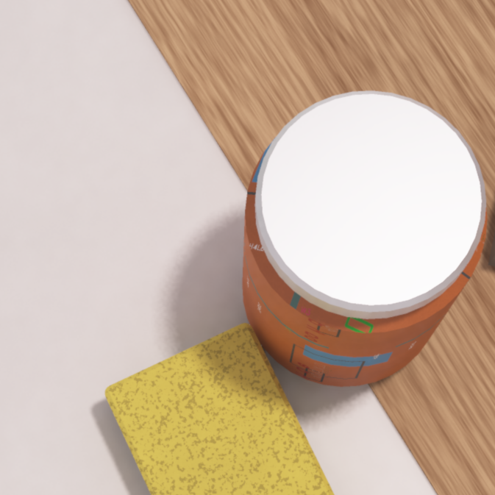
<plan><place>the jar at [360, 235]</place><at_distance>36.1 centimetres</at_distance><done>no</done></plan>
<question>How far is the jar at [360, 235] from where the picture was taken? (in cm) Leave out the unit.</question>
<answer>49.4</answer>
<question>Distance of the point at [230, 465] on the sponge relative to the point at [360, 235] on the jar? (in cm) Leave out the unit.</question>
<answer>13.6</answer>
